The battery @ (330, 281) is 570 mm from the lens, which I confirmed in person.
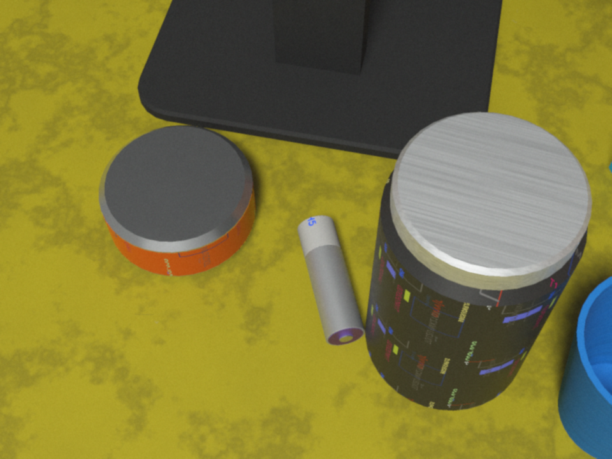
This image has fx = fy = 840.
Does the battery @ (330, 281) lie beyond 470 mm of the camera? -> yes
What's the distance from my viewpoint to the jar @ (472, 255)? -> 397 mm
